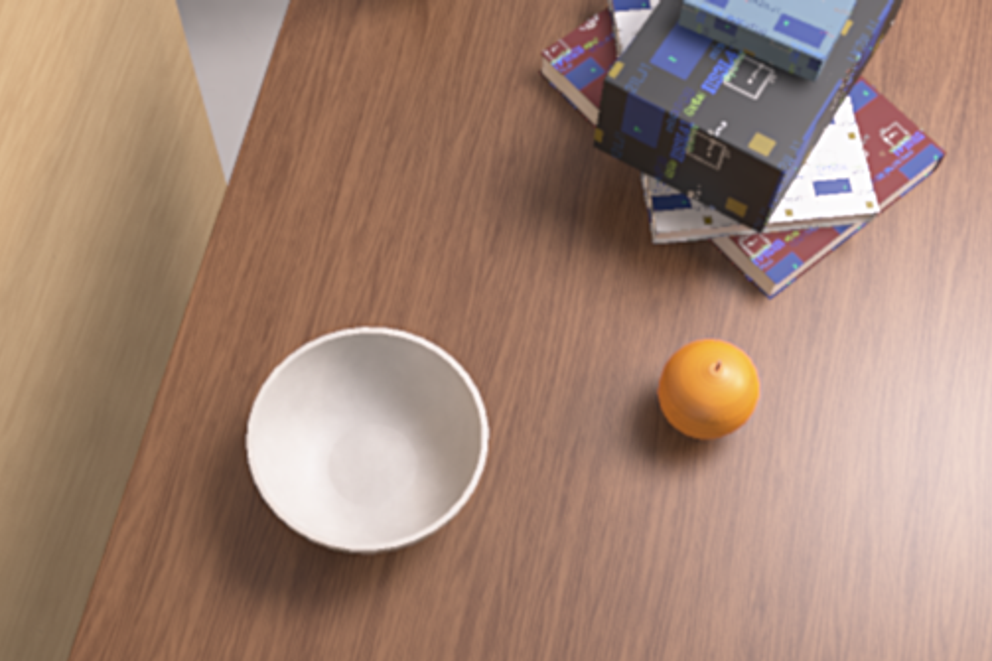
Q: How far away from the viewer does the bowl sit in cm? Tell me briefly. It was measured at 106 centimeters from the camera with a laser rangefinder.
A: The z-distance from the camera to the bowl is 106 cm.
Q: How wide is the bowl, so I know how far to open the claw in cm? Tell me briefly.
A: In reality, the bowl is 17.7 cm wide.
